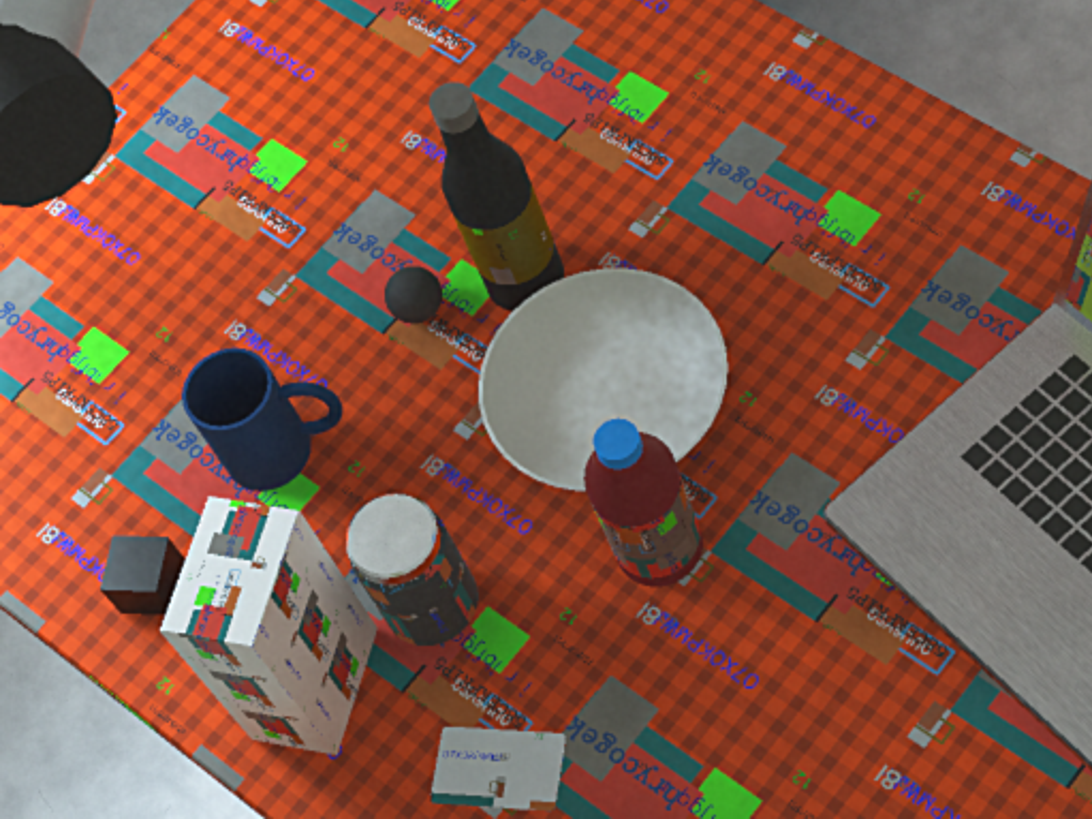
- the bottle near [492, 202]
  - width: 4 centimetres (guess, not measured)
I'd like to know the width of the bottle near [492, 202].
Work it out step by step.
Depth ≈ 178.5 cm
Endpoints: (452, 208), (526, 175)
Span in the image = sqrt((526 - 452)^2 + (208 - 175)^2) = 81 px
Focal length ≈ 2570 px
Actual span = depth * span in the image / focal length = 178.5 * 81 / 2570 = 5.6 cm
